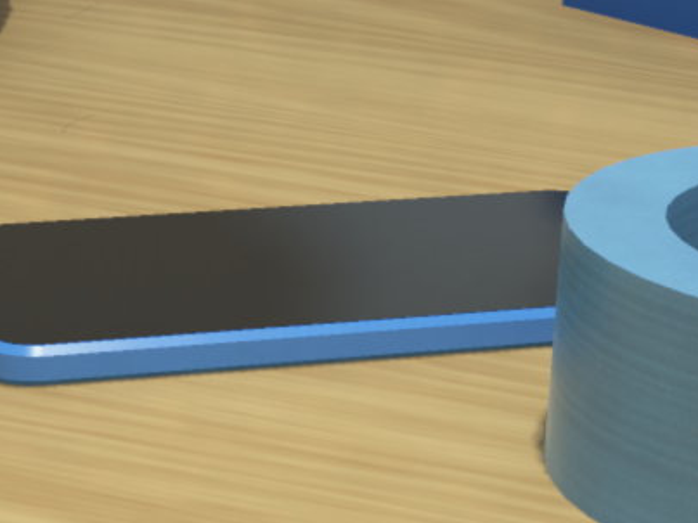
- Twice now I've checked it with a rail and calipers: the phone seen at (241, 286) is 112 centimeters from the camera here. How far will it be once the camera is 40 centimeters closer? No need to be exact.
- 72 centimeters
